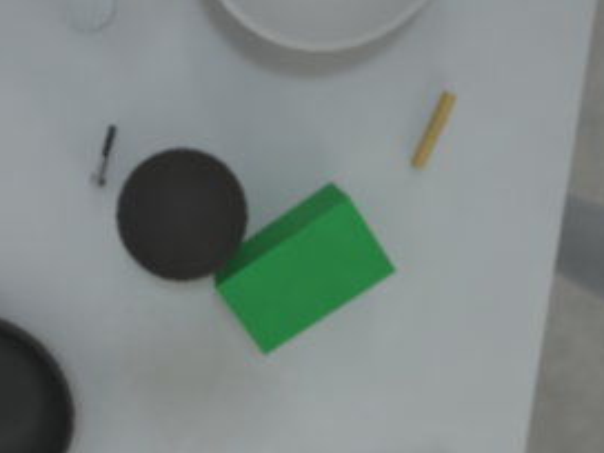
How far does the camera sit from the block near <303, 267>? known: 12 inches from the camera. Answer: The stated value is 12 inches.
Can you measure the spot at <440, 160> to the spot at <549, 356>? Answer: Straight line: 46.9 inches.
